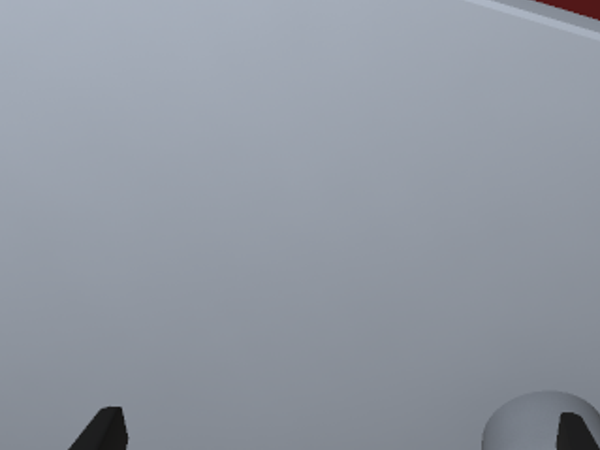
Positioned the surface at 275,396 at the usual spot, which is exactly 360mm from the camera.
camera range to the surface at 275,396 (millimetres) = 360
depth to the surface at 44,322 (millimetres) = 355
